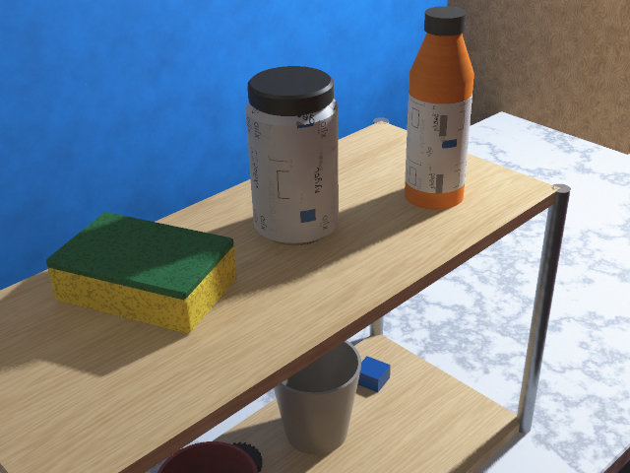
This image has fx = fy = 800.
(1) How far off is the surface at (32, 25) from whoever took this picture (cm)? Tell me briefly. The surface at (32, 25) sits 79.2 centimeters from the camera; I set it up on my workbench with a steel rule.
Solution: 79.2 centimeters.
